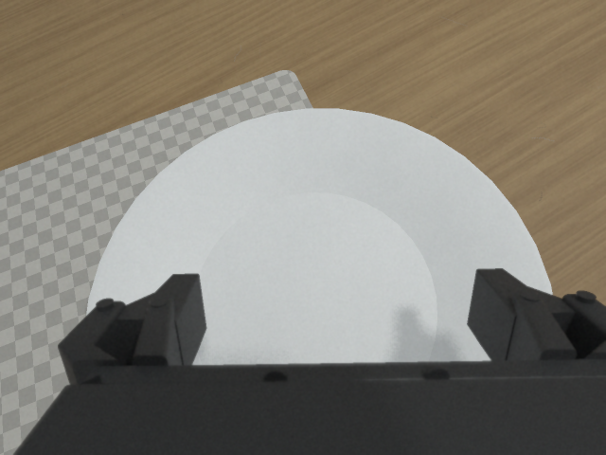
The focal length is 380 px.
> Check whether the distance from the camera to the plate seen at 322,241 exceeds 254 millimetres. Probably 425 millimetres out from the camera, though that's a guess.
no
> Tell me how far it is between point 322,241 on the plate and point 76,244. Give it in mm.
147 millimetres
